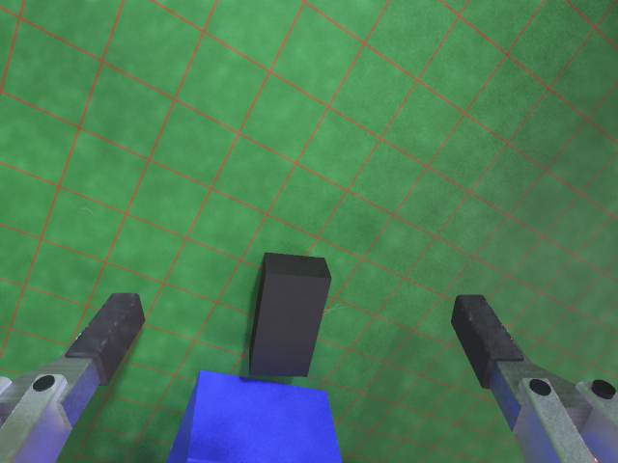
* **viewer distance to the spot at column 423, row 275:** 15 cm
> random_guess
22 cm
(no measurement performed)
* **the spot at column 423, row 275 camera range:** 15 cm
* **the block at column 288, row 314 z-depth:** 14 cm
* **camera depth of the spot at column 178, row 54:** 11 cm
